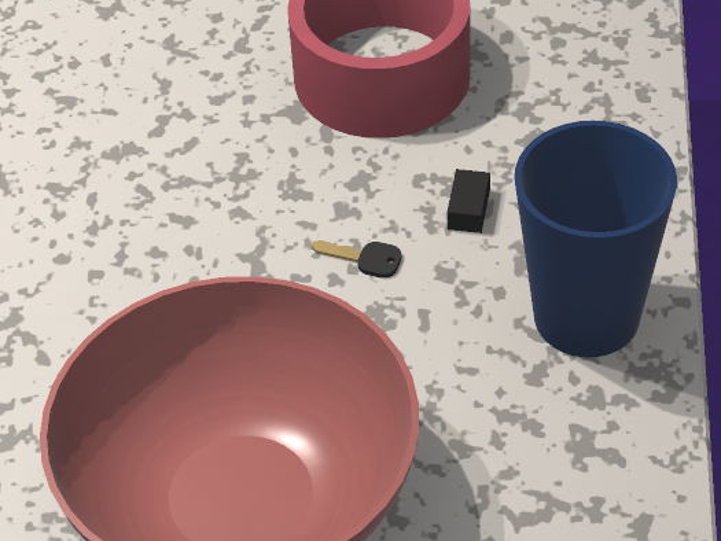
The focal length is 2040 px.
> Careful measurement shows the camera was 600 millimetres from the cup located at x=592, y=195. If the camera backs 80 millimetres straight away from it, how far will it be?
680 millimetres
